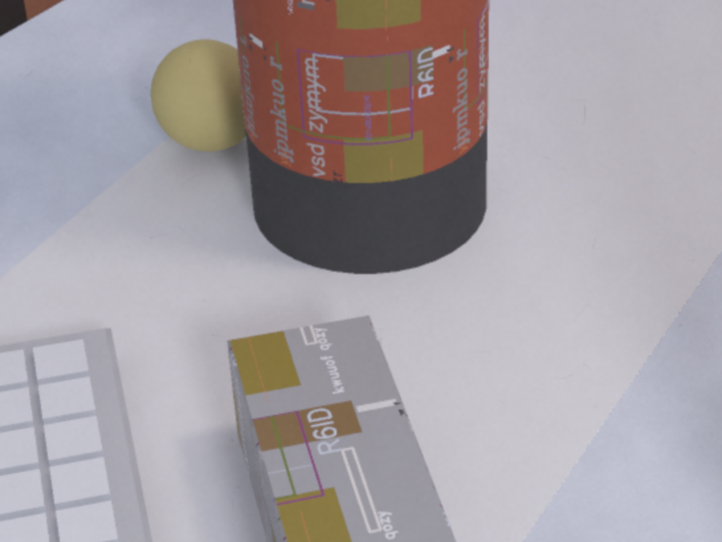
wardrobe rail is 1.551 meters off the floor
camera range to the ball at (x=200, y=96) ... 0.663 meters
